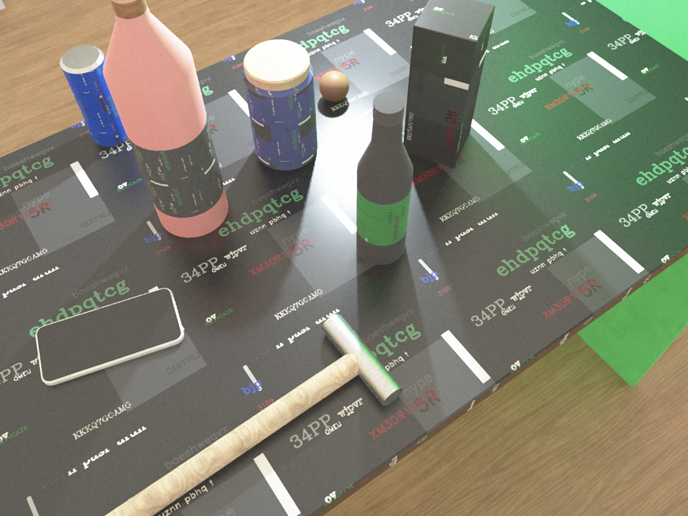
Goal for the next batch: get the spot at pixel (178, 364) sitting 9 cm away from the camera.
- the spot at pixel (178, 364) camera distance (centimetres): 73
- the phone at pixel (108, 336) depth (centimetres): 75
